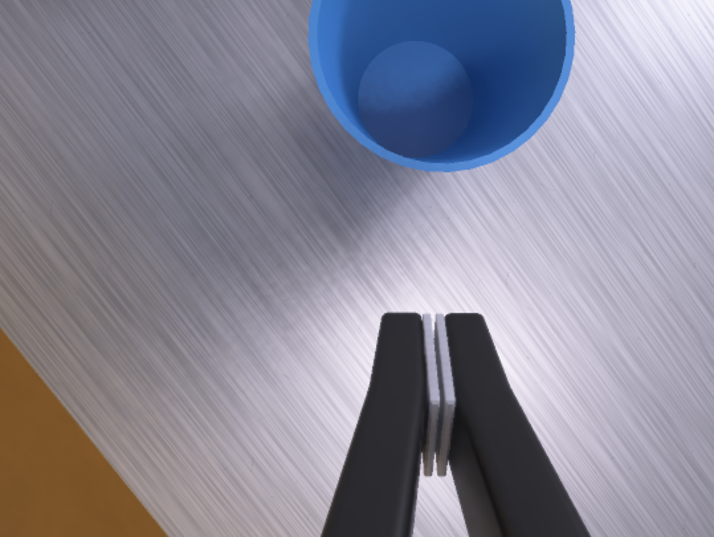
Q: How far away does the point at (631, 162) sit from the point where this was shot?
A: about 276 mm
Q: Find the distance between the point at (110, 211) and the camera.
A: about 279 mm
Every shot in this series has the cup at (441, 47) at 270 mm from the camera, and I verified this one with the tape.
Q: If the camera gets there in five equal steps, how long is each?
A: 54 mm
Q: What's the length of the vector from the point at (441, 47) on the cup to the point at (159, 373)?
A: about 222 mm
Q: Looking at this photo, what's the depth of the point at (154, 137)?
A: about 278 mm
